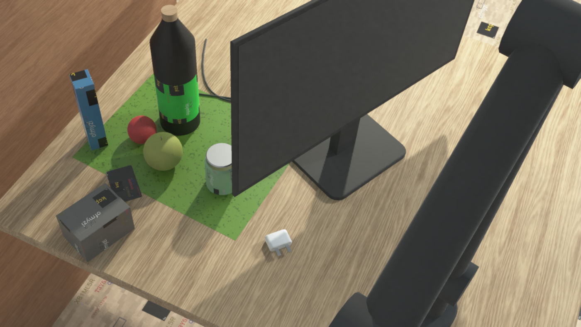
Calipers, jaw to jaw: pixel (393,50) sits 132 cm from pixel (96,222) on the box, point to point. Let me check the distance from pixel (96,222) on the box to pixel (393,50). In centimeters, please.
It comes to 132 cm.
